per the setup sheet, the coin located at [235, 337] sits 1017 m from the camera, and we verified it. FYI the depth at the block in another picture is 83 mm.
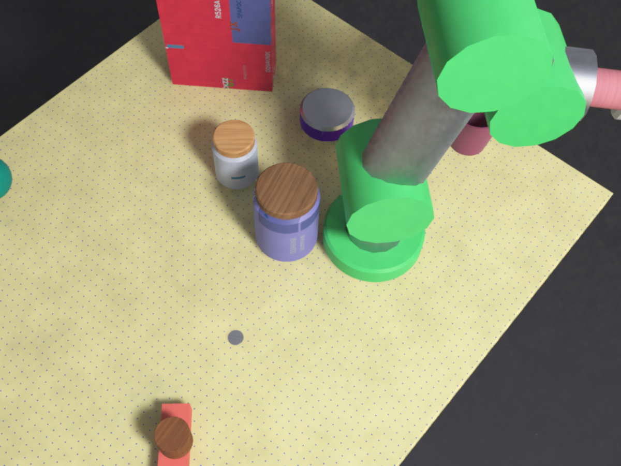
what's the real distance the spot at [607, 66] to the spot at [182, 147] 1424 mm.
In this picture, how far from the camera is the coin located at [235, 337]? Roughly 1017 mm. The 1017 m figure must have the wrong number or unit.
